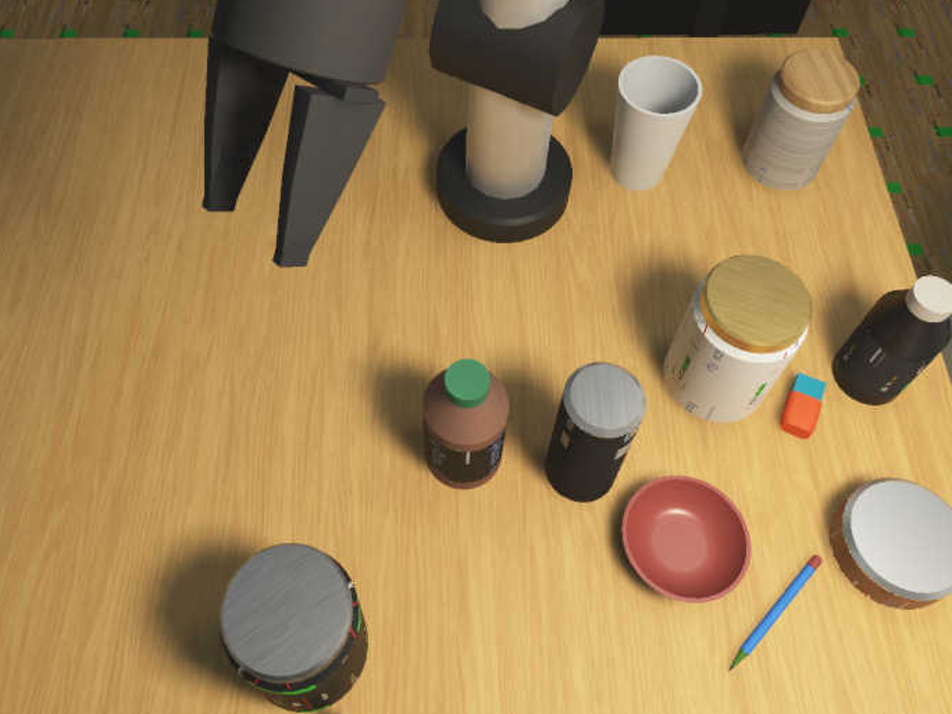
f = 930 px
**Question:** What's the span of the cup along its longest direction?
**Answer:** 12 centimetres.

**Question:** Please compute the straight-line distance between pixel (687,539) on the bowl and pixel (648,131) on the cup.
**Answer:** 32.4 centimetres.

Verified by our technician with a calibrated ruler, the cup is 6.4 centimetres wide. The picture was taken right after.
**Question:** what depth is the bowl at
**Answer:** 71.5 centimetres.

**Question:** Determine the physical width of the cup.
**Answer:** 6.4 centimetres.

